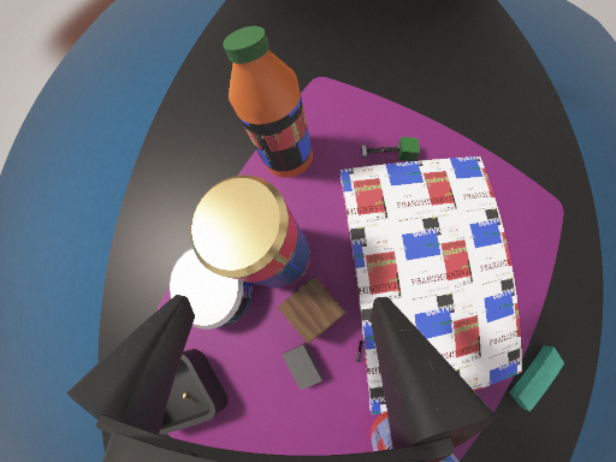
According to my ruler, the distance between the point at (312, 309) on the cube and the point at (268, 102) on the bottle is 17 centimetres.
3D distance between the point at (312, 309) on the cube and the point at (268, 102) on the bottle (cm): 17
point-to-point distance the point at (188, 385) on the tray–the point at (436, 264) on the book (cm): 30
